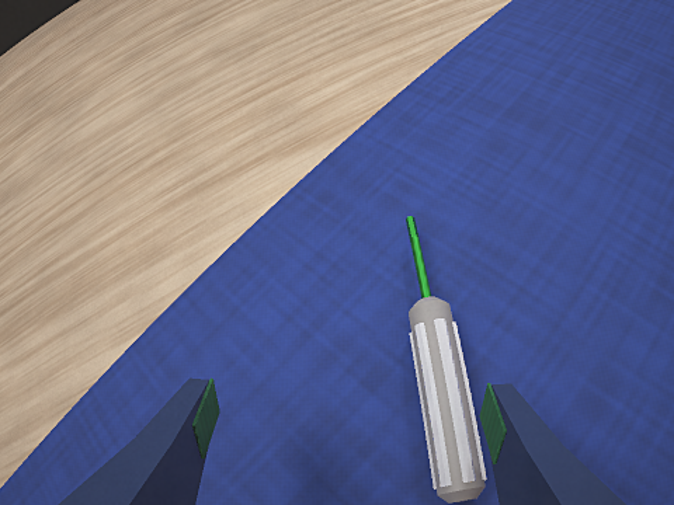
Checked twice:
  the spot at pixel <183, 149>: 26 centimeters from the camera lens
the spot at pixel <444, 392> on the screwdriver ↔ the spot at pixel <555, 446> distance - 5.1 centimeters
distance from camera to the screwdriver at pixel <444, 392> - 13.8 centimeters
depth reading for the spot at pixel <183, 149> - 26 centimeters
